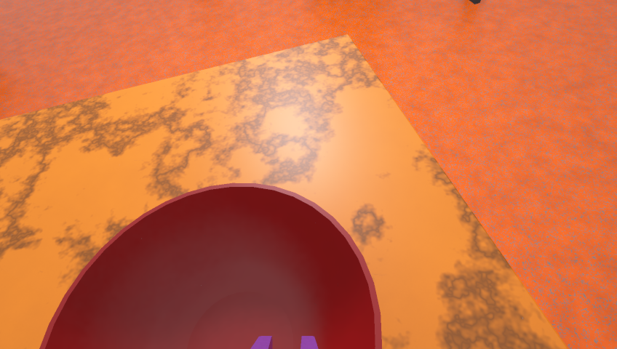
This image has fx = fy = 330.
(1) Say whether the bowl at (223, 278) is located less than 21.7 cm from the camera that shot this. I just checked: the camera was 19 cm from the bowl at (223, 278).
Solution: yes
